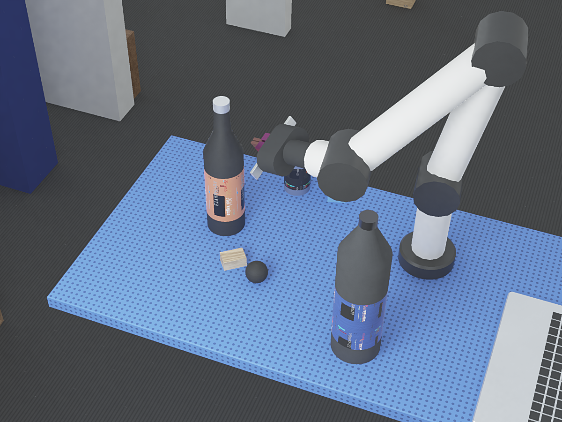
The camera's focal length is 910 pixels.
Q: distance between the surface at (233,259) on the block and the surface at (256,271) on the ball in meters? 0.07 meters.
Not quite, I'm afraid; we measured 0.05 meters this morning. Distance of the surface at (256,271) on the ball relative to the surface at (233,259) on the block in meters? 0.05 meters.
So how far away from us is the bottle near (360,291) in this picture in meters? 1.1 meters.
